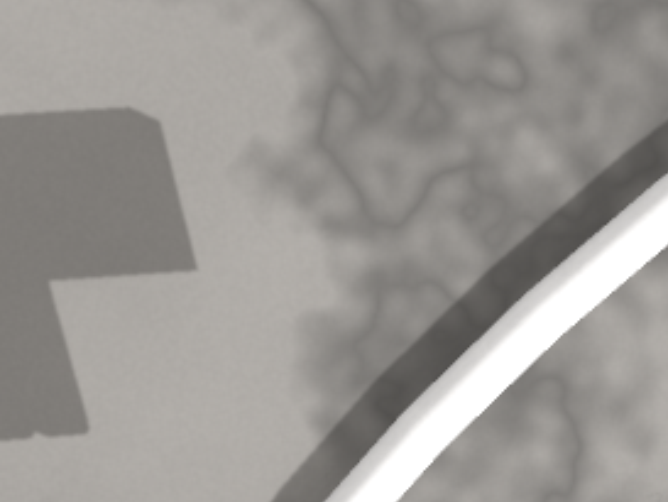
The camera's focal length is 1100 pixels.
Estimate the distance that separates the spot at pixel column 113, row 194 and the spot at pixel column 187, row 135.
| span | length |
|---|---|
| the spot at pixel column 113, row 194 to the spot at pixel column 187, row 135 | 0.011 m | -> 0.011 m
